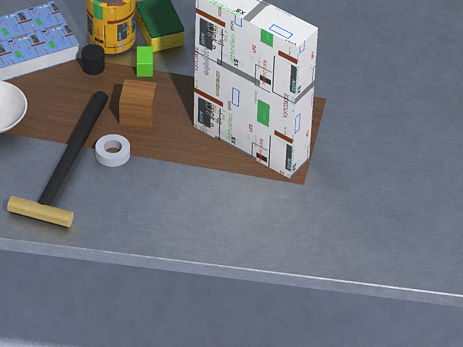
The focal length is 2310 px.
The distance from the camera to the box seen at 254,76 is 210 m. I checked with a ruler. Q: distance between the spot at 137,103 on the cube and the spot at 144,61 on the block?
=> 0.13 m
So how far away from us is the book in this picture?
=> 4.17 m
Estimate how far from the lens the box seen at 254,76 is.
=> Roughly 3.88 m. The 210 m figure must have the wrong number or unit.
